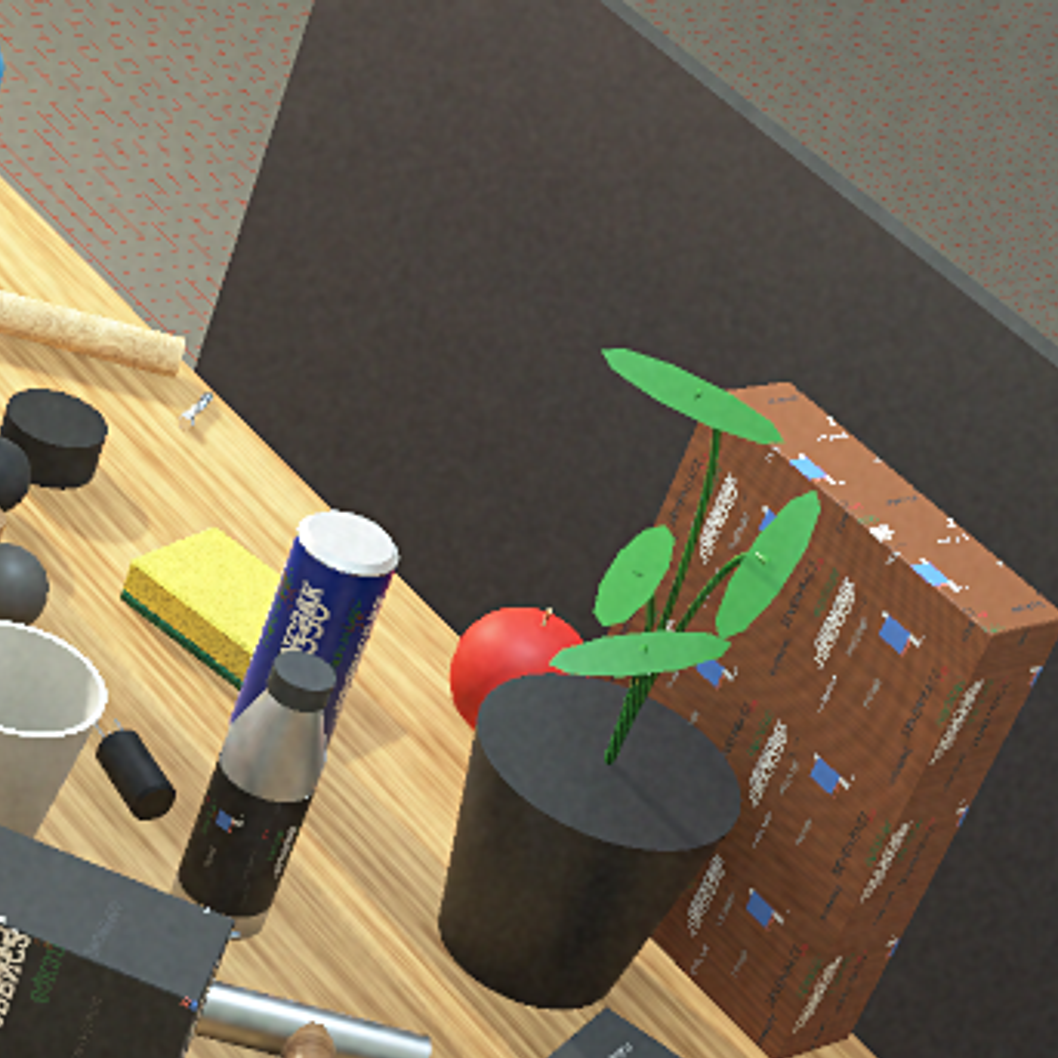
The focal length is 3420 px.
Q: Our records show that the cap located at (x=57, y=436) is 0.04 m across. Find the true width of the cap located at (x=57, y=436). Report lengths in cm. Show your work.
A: Physical size = 4.0 cm, as given
Answer: 4.0 cm
